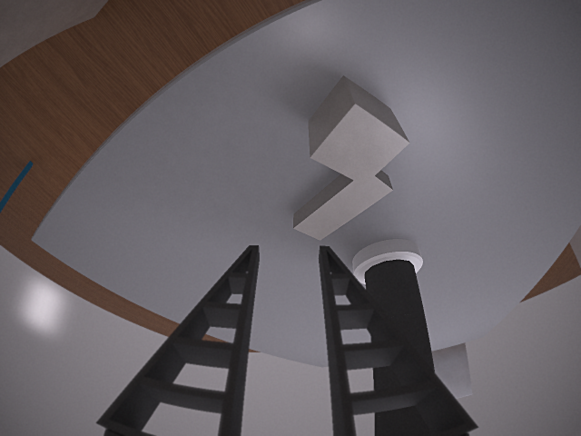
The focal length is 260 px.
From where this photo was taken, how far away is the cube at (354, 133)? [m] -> 0.13
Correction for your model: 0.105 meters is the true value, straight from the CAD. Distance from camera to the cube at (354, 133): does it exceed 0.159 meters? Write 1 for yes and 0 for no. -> 0
